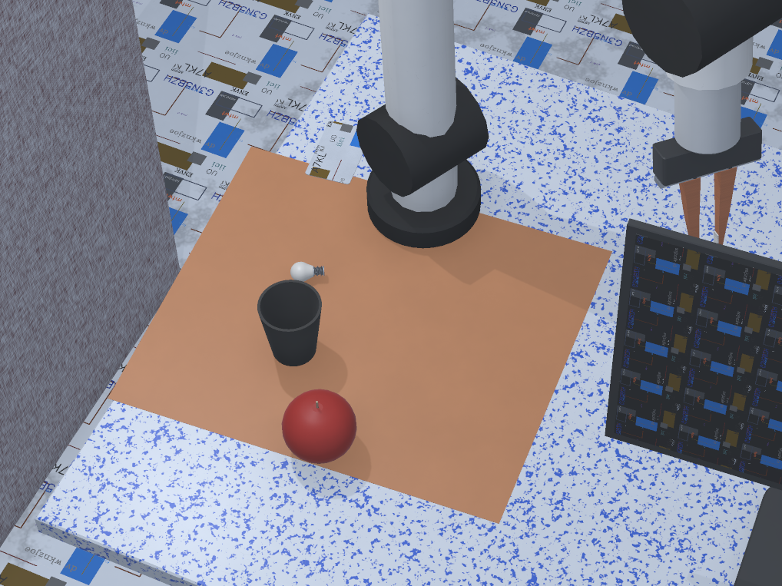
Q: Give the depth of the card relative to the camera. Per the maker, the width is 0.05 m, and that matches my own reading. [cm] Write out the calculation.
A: Actual size ≈ 5.0 cm (given)
Edge pixels: (318, 144), (358, 162)
Size in pixels = √((358 − 318)² + (162 − 144)²) = 44 px
Focal length ≈ 2080 px
Distance from the camera = focal length × actual size ÷ size in pixels = 2080 × 5.0 ÷ 44 = 236.4 cm
